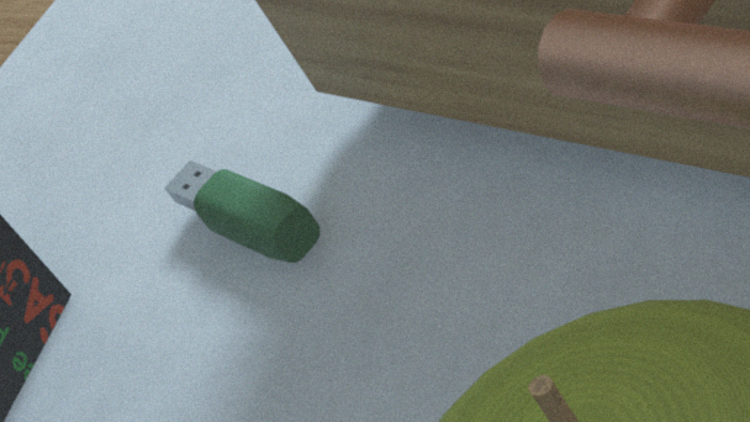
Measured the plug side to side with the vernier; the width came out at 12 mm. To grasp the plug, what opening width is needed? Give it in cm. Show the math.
Actual size = 1.2 cm (from the question)
There's nothing to calculate: the width is 1.2 cm.
